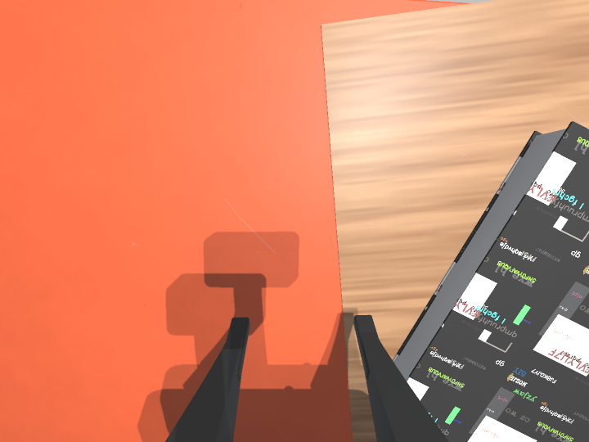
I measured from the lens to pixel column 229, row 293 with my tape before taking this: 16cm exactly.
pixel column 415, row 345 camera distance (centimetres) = 15
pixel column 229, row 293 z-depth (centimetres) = 16
